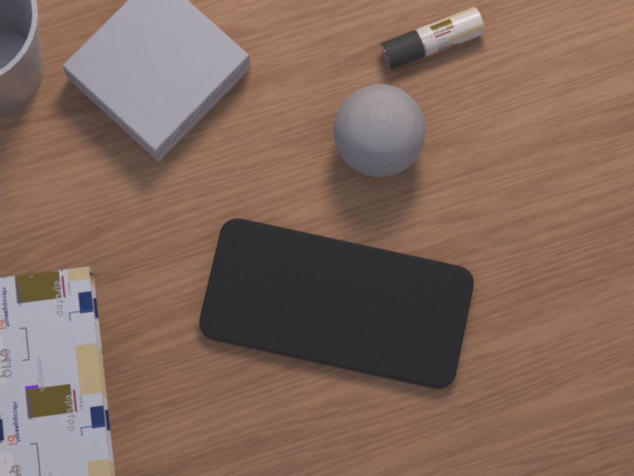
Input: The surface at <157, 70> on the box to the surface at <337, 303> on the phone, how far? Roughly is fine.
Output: Around 7 inches.
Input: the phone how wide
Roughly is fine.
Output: Roughly 3 inches.
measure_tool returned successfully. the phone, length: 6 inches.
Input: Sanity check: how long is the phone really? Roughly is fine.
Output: The answer is 6 inches.
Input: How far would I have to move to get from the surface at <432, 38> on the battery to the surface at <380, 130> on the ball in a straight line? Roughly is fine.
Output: It comes to 3 inches.
